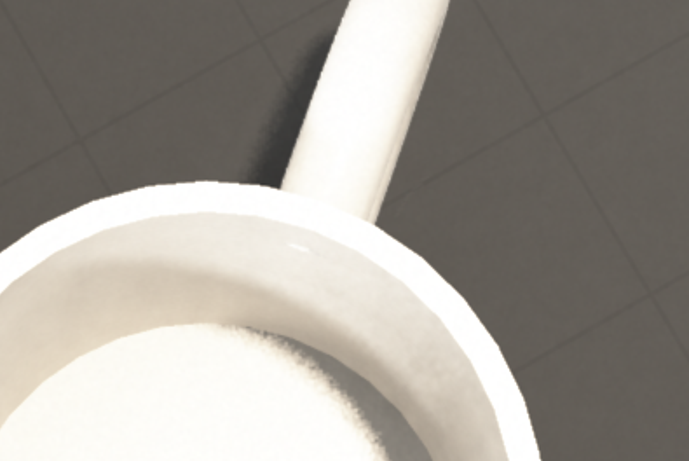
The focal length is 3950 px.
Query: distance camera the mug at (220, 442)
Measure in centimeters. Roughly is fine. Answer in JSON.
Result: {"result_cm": 48}
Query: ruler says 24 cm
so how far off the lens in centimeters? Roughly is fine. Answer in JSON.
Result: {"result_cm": 24}
